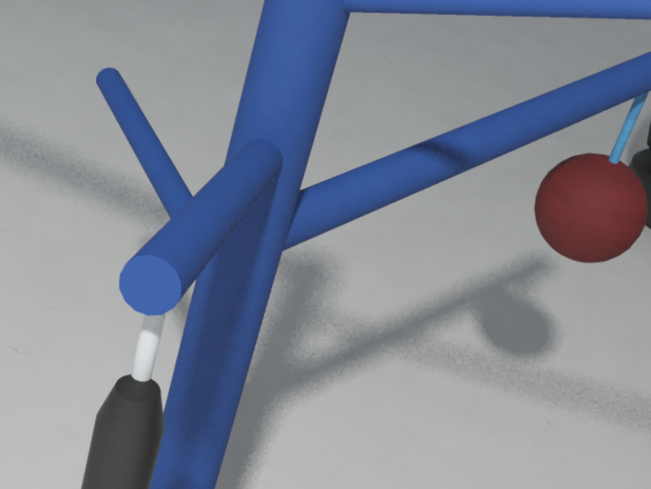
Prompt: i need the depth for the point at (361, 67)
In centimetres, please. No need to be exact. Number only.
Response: 95

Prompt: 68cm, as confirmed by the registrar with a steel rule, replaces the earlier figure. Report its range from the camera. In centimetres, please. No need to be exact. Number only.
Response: 68

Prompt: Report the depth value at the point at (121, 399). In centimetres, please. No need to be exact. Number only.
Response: 12

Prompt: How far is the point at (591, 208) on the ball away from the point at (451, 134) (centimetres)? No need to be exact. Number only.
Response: 7

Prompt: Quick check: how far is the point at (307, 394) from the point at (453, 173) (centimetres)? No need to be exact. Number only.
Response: 16

